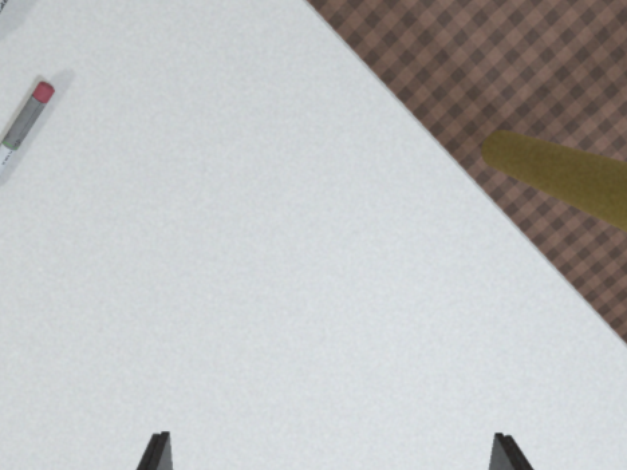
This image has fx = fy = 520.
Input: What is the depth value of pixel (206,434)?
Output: 39.9 cm
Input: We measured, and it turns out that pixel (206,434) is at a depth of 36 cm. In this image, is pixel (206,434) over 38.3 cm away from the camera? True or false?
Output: false
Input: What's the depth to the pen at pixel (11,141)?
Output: 29 cm
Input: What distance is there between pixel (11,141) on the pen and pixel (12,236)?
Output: 6 cm
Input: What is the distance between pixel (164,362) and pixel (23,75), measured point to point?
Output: 19.1 cm
